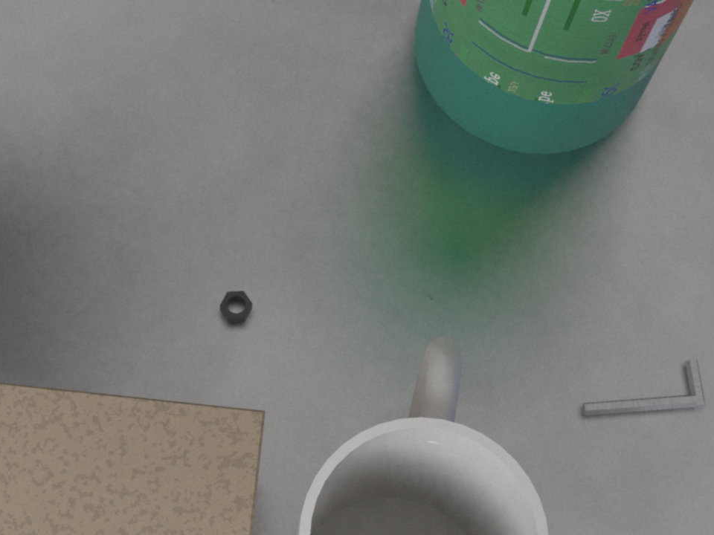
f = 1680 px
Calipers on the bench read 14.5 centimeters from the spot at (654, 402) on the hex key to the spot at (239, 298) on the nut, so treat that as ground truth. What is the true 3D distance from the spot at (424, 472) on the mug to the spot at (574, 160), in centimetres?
14.6
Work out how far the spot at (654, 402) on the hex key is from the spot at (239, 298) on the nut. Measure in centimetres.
14.5
